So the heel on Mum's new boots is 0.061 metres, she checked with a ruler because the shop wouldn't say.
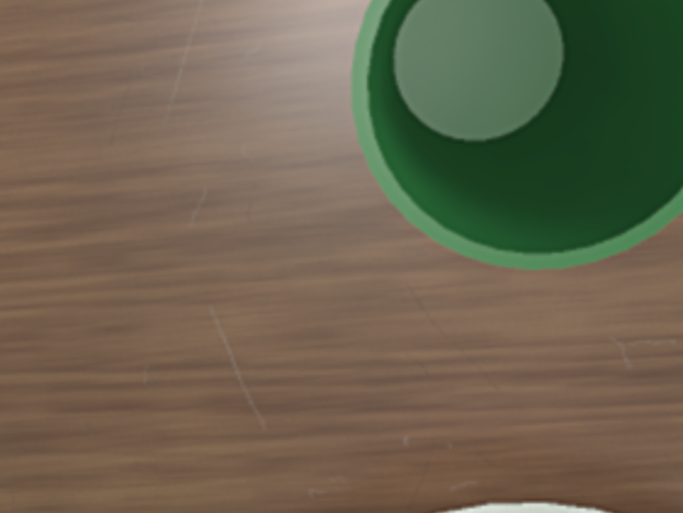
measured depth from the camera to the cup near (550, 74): 0.266 metres.
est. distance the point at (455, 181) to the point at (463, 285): 0.061 metres.
